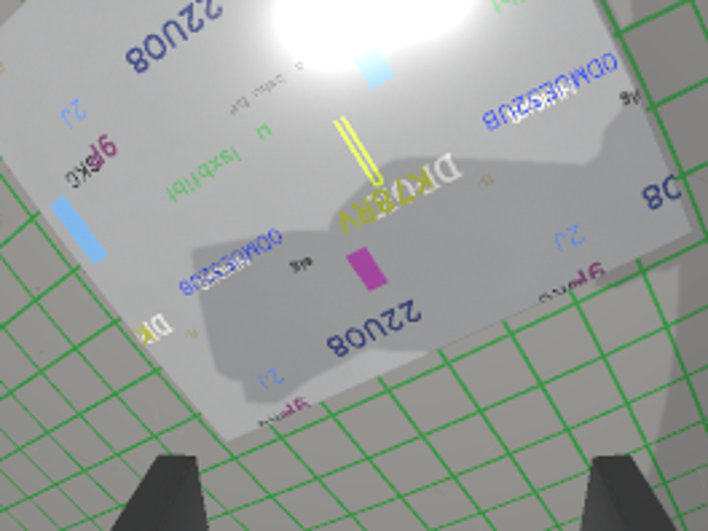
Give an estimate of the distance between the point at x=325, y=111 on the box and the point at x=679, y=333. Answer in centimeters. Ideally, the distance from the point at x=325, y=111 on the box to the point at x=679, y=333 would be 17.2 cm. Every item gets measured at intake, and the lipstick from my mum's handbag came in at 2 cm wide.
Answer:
16 cm
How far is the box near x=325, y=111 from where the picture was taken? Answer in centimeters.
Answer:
13.4 cm
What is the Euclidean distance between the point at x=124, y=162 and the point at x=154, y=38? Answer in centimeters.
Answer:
2.9 cm
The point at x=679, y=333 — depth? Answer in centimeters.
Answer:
22.1 cm
